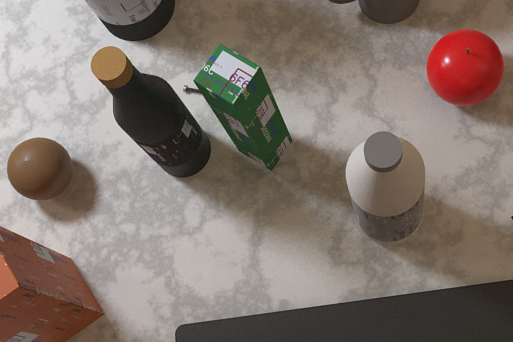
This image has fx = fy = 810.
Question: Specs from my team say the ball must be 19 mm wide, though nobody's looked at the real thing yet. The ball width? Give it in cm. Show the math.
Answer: Distance ≈ 84.5 cm
Edges: (7, 168), (72, 168)
Apparent size = 72 − 7 = 65 px
Actual size = distance × apparent size / focal length = 84.5 × 65 / 810 = 6.8 cm
